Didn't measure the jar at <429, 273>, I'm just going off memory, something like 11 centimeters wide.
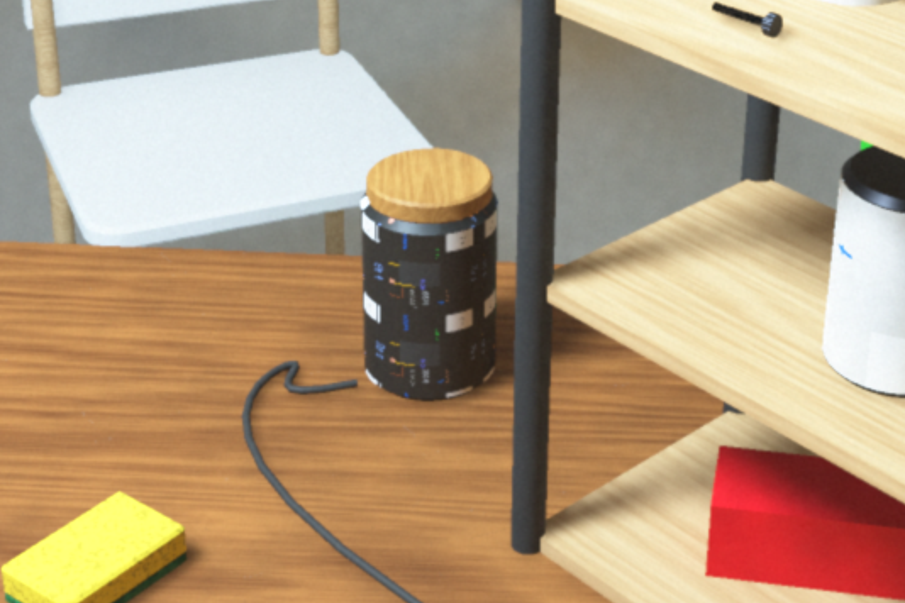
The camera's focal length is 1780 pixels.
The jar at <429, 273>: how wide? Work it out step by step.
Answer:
Distance from the camera ≈ 116.1 cm
Edge pixels: (363, 275), (495, 275)
Span in the image = 495 − 363 = 132 px
Physical span = distance from the camera × span in the image / focal length = 116.1 × 132 / 1780 = 8.6 cm
